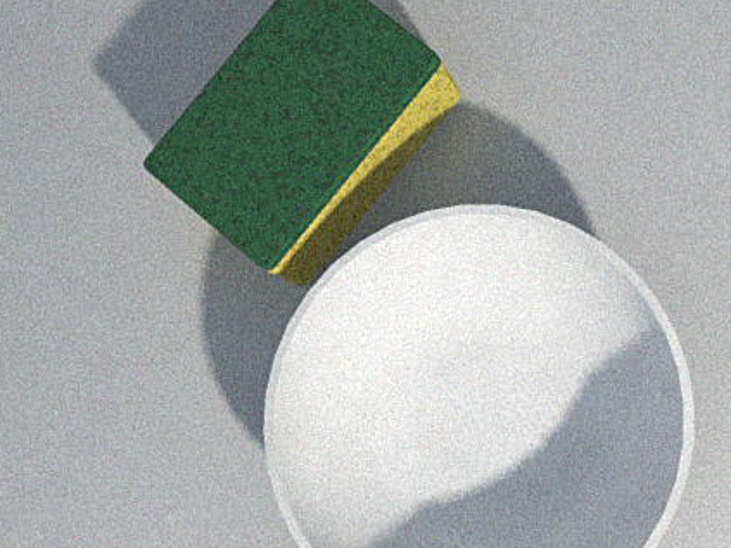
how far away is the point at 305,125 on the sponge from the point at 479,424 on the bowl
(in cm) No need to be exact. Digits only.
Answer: 11
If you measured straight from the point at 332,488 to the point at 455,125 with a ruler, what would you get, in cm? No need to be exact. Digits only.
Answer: 13
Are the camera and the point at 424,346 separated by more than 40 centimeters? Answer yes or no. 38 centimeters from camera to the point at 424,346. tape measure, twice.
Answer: No
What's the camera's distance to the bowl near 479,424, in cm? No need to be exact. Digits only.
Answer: 37
